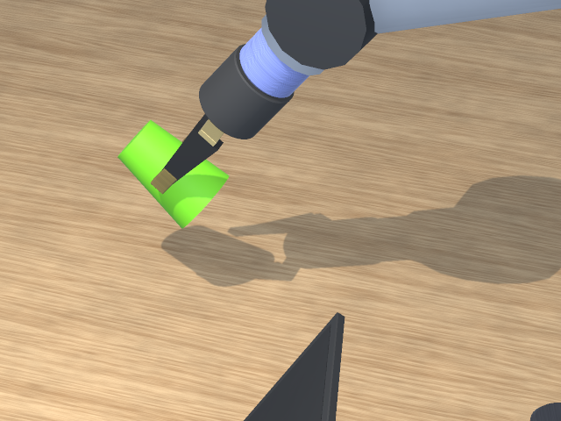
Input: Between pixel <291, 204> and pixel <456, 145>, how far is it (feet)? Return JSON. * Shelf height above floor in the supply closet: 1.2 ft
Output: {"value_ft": 0.8}
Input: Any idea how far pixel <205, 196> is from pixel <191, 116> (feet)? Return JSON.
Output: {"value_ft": 1.5}
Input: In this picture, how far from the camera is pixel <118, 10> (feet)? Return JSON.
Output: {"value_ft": 8.6}
